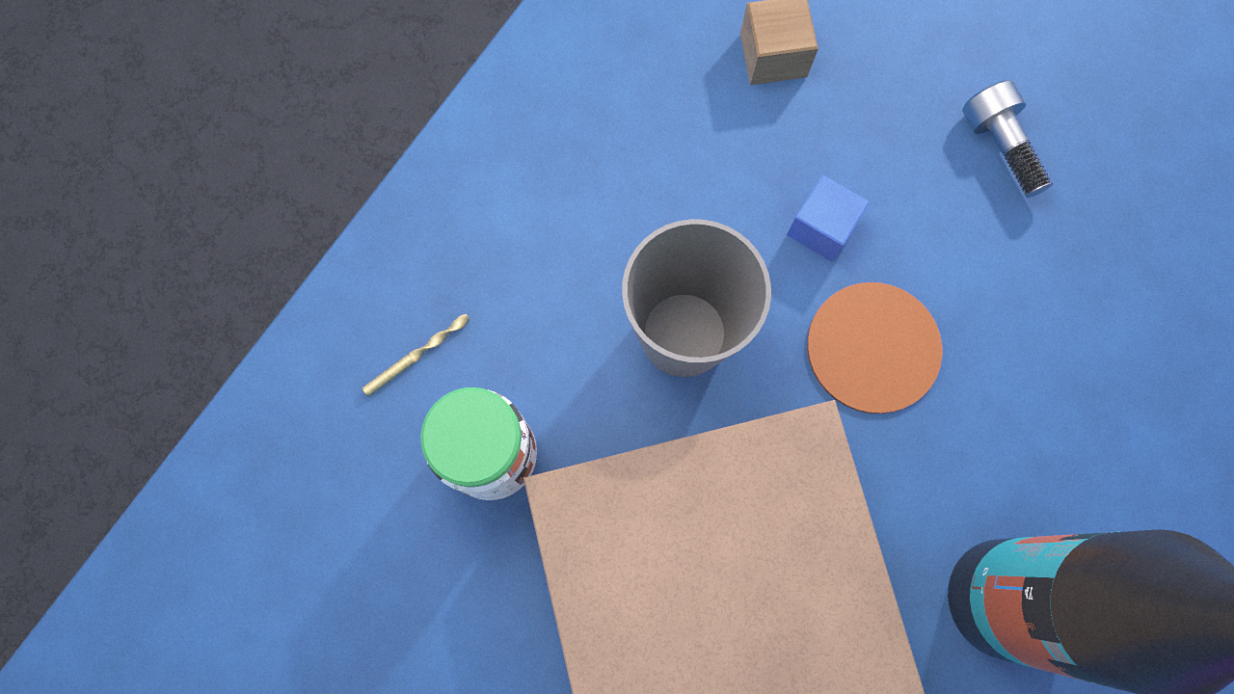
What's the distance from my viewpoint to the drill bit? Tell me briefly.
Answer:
The drill bit has a depth from the camera of 64.4 centimeters.
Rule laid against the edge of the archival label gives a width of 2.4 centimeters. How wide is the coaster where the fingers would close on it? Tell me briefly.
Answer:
The span of the coaster from edge to edge is 9.1 centimeters.
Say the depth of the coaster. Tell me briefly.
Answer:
The distance between the lens and the coaster is 64.6 centimeters.
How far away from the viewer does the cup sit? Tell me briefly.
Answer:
The range from the camera to the cup is 65.3 centimeters.
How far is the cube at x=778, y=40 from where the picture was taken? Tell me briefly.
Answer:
The cube at x=778, y=40 is at a depth of 65.5 centimeters.
